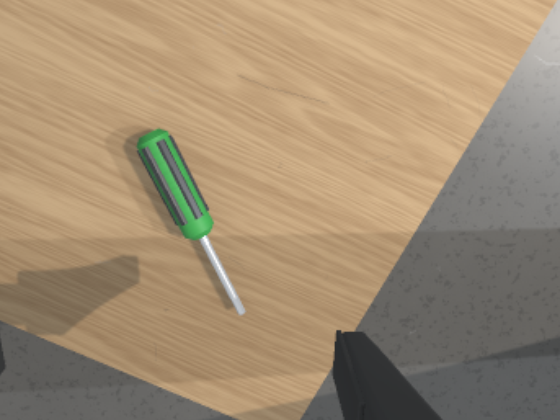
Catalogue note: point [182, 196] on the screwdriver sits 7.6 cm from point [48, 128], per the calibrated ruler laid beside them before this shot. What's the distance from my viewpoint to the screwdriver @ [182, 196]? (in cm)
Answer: approximately 20.6 cm
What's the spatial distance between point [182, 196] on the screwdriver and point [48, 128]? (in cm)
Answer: 7.6 cm
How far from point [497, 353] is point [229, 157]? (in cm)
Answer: approximately 17.8 cm
